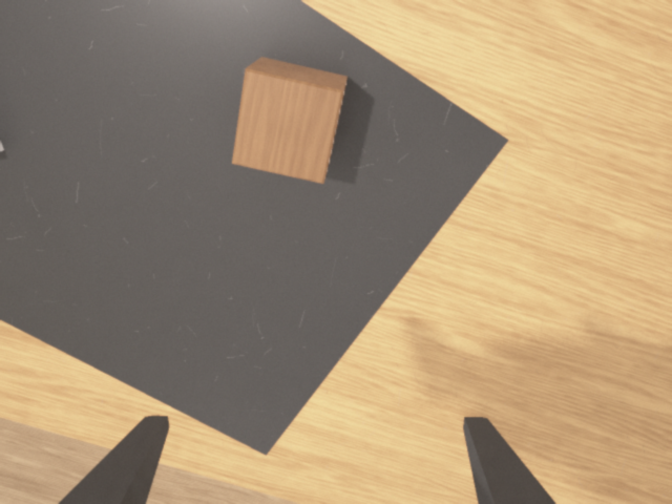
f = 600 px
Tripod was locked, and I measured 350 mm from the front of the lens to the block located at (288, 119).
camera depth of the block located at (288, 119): 350 mm.
